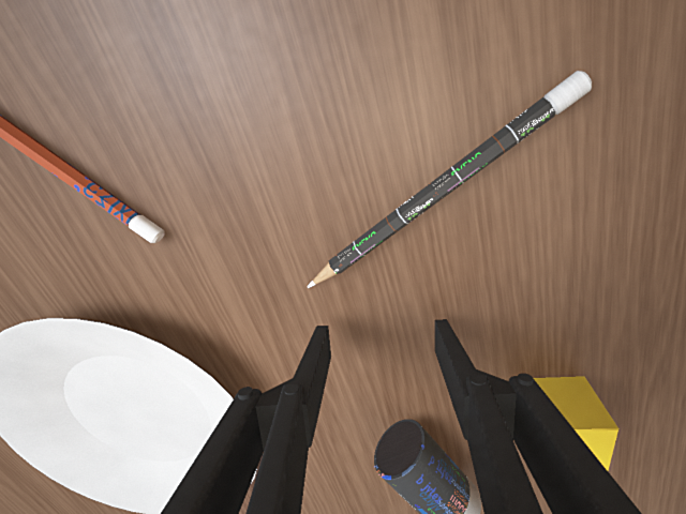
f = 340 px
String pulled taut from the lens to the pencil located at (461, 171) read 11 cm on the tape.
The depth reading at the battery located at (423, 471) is 14.8 cm.
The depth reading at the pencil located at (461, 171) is 11 cm.
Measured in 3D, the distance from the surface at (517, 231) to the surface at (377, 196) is 5.5 cm.
